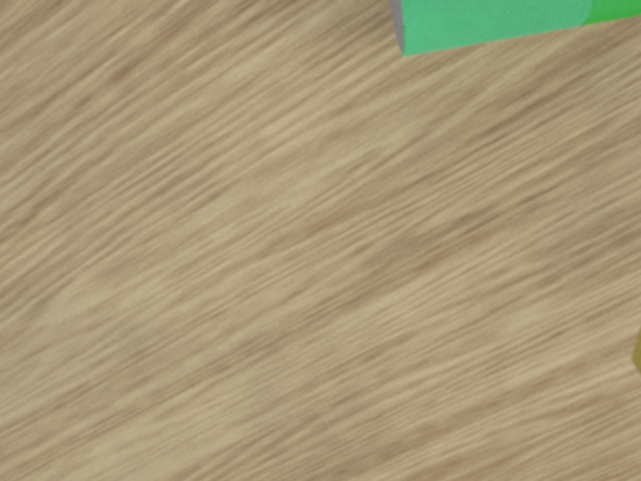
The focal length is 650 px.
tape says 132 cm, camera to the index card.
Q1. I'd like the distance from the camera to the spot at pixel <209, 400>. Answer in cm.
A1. 20.9

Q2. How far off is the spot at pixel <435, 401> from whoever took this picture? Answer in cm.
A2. 21.1

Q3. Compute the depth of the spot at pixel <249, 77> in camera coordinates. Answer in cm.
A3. 15.9

